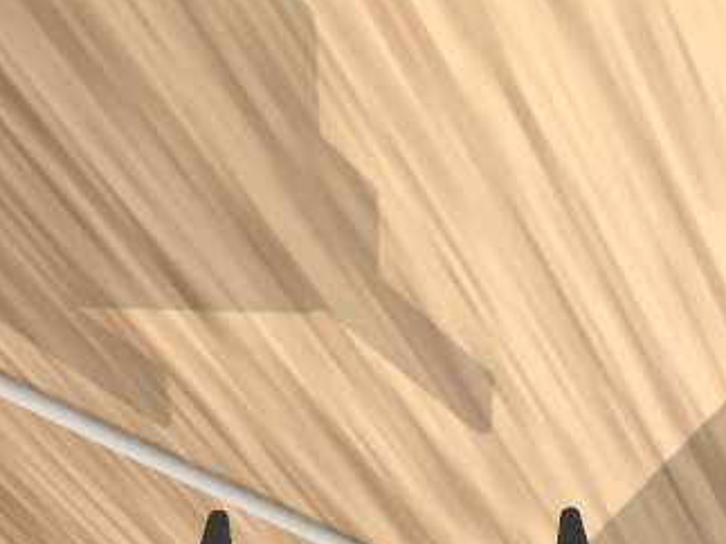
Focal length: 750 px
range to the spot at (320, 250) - 0.131m
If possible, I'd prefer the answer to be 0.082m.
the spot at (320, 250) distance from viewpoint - 0.131m
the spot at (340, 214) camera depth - 0.127m
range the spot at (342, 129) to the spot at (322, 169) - 0.008m
